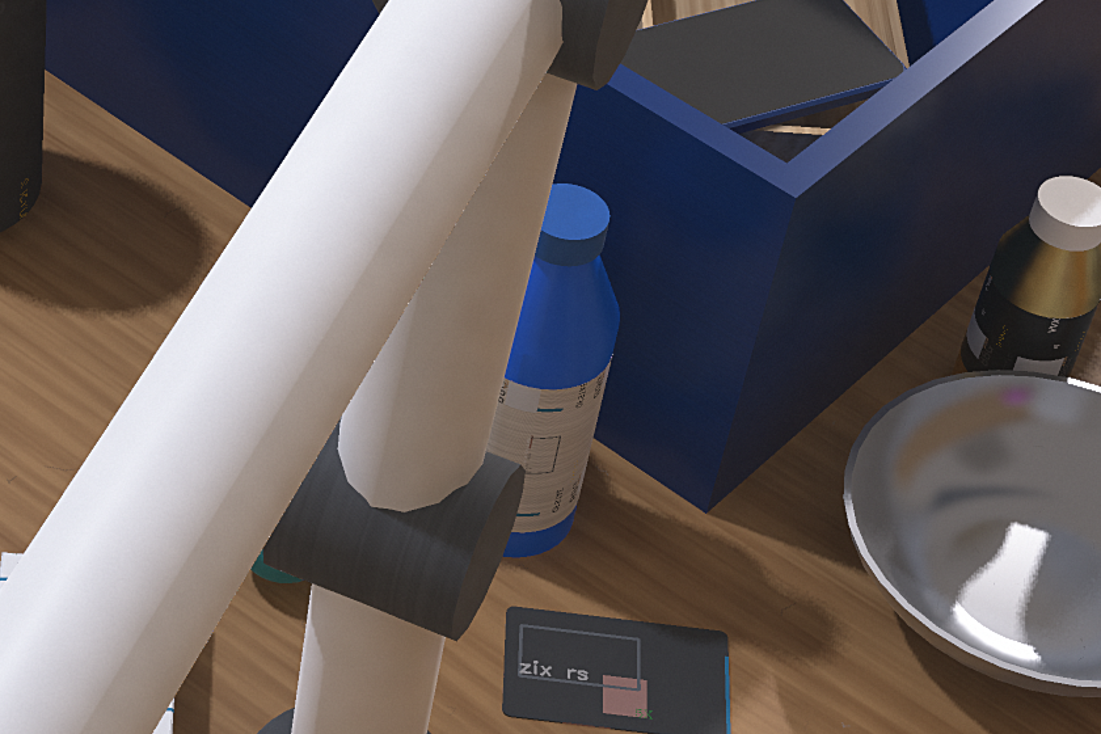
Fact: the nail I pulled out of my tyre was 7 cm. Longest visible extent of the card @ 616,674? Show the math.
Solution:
Depth ≈ 109.4 cm
Endpoints: (504, 660), (729, 687)
Size in pixels = √((729 - 504)² + (687 - 660)²) = 227 px
Focal length ≈ 2880 px
Real size = depth · size in pixels / focal length = 109.4 · 227 / 2880 = 8.6 cm
